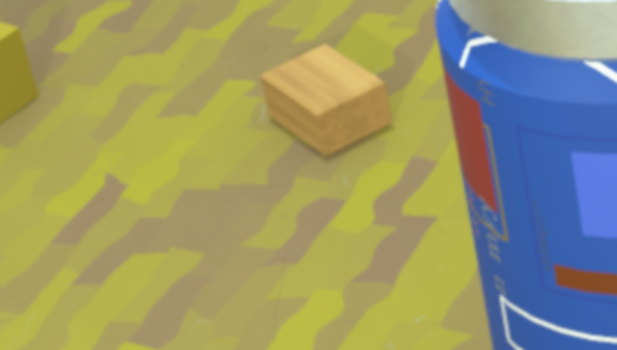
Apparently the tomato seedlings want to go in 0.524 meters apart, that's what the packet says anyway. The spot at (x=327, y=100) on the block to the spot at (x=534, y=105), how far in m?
0.181 meters
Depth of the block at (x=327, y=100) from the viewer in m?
0.566 meters
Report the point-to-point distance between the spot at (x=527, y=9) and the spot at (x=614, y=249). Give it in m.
0.047 meters
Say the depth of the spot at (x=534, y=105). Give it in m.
0.388 meters
